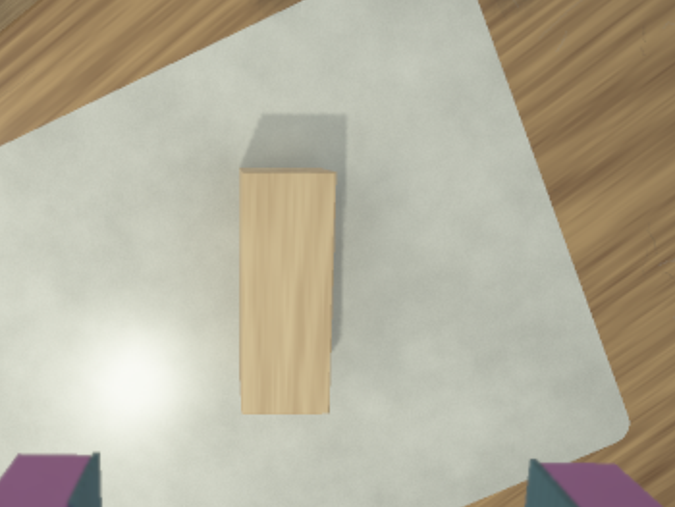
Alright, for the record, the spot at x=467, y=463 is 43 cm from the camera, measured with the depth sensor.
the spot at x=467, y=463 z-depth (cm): 43
